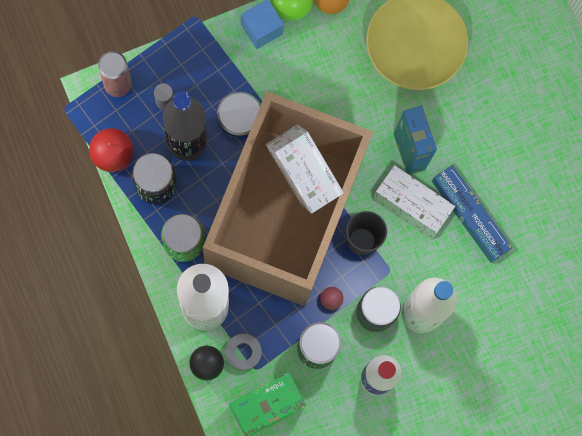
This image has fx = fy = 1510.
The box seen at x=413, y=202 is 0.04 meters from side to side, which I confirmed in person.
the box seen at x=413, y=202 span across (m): 0.04
